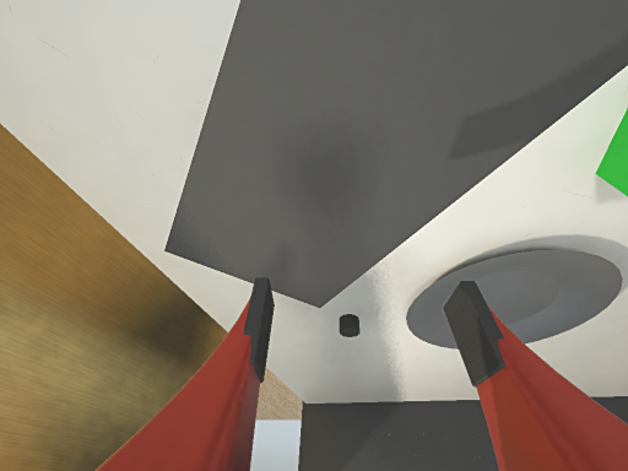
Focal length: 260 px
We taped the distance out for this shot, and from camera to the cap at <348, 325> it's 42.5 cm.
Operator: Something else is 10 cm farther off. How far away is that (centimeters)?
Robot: 52.5 cm
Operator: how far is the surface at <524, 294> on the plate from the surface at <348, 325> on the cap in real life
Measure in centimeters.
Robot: approx. 25.8 cm
